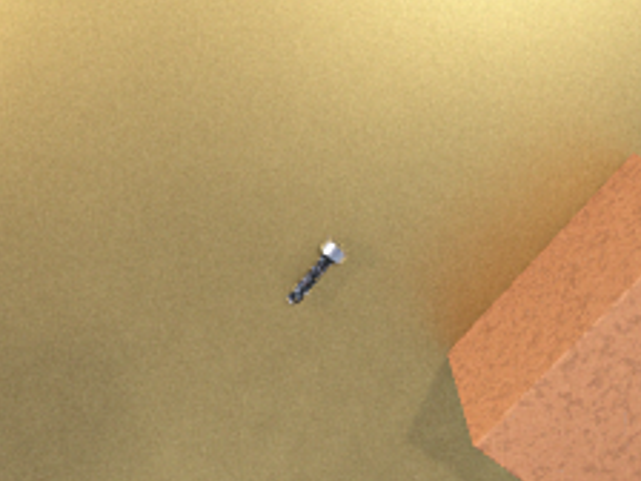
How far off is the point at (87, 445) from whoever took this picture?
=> 372 mm
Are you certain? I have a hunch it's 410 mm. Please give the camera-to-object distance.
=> 372 mm
